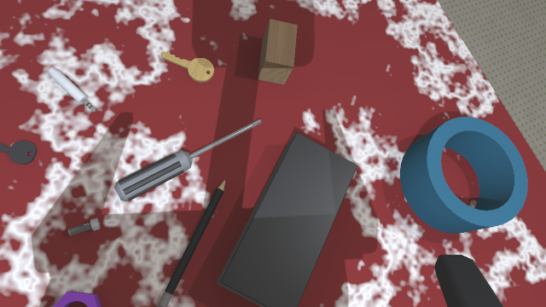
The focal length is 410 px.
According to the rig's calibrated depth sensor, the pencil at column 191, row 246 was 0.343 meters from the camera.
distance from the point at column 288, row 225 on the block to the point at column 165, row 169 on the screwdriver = 0.113 meters
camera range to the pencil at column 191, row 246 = 0.343 meters
